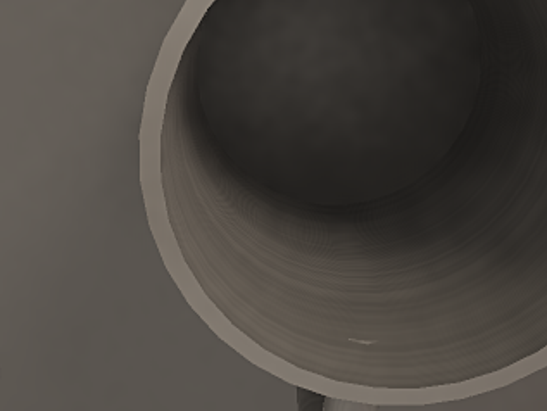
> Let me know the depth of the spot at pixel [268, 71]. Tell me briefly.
19 cm.
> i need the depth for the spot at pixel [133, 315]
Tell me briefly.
I'd estimate 21.5 cm.
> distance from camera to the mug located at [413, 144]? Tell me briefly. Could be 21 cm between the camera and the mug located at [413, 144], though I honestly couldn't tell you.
19.8 cm or so.
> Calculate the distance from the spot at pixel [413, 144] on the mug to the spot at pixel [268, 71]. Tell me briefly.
~4.3 cm
